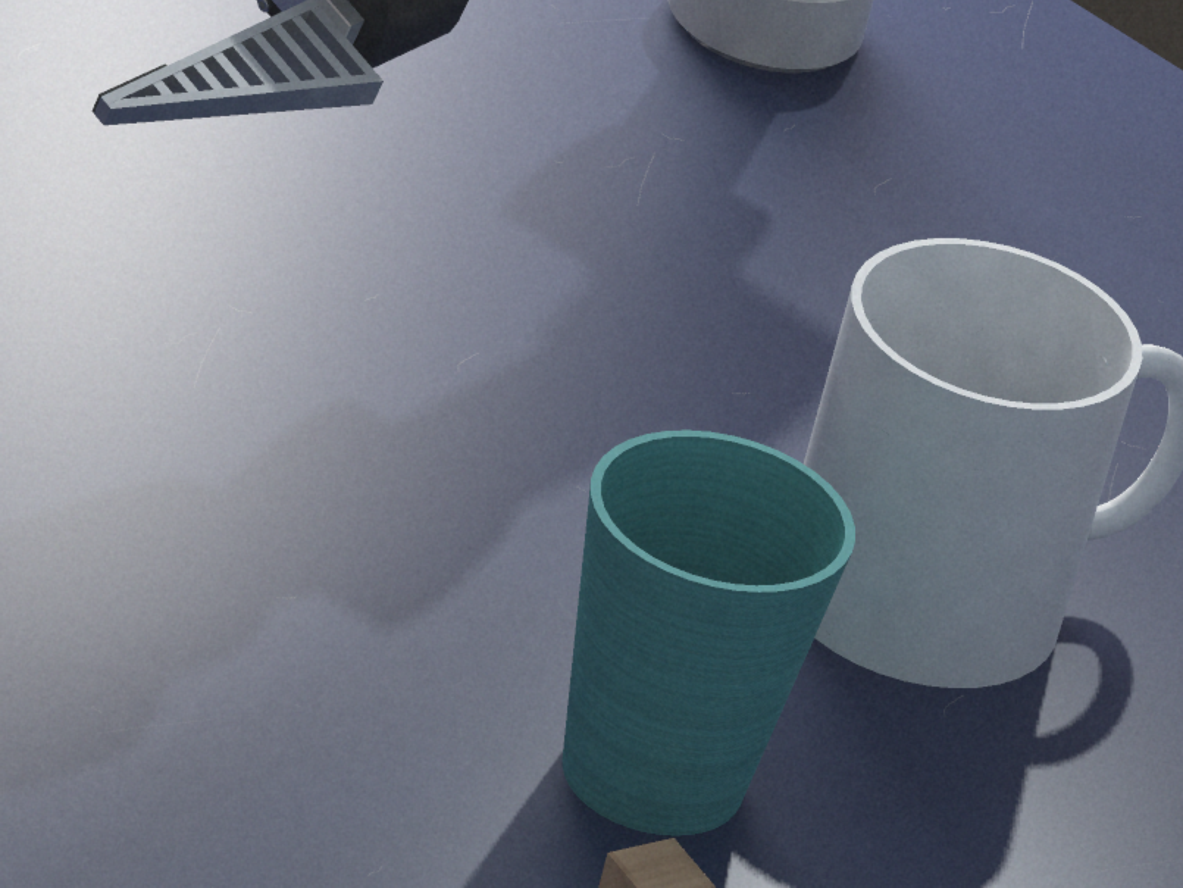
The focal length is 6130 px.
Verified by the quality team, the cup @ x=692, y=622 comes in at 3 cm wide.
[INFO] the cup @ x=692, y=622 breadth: 3 cm
